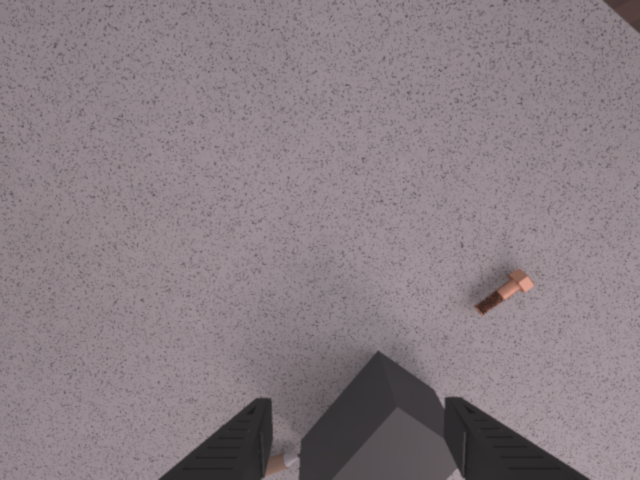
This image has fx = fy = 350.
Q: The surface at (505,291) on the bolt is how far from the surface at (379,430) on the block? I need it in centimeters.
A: Approximately 10.6 cm.
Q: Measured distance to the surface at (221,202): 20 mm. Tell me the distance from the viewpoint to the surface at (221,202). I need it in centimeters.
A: That 20 mm doesn't fit this picture. I'd estimate 20 cm.
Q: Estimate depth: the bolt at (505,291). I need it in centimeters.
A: Approximately 20.3 cm.
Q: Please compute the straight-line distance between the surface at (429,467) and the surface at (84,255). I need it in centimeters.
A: Approximately 22.3 cm.
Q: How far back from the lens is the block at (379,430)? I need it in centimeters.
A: Approximately 17 cm.
